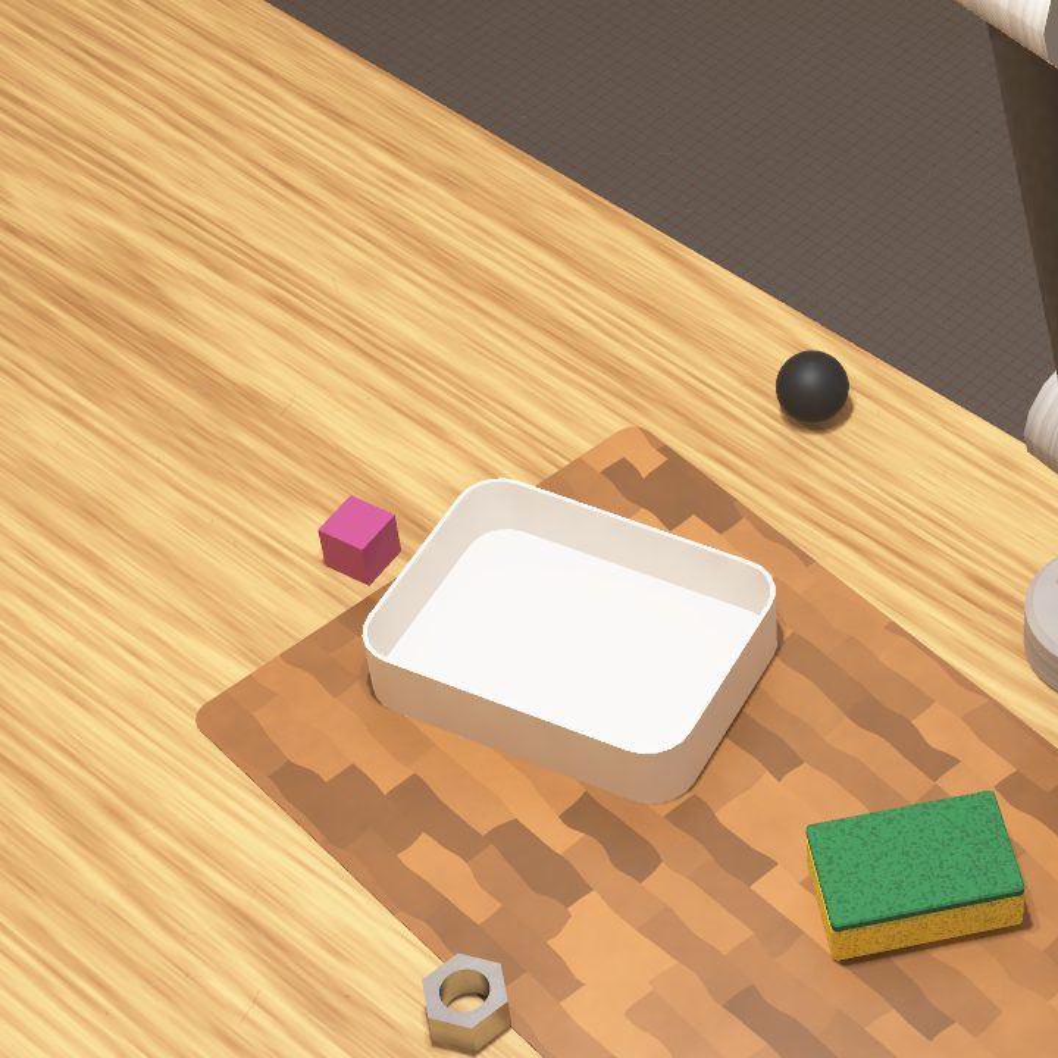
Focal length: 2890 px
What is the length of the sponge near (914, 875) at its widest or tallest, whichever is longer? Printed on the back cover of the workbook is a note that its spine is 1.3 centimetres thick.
10 centimetres.
